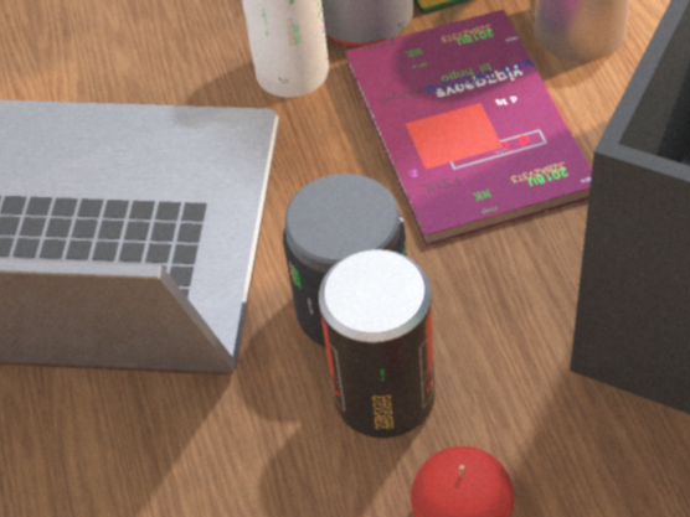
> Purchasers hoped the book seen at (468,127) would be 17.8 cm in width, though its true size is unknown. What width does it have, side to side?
13.4 cm
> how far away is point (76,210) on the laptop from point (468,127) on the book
29.2 cm
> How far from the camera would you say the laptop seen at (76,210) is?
98.9 cm
